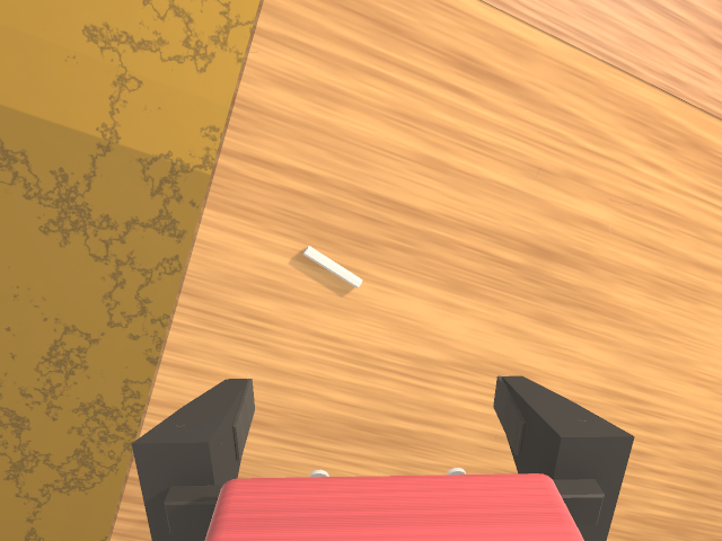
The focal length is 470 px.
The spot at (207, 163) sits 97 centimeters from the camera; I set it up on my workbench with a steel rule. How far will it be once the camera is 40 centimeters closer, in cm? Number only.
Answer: 57
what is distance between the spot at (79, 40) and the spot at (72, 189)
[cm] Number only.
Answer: 28.2
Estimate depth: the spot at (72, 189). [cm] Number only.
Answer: 94.6
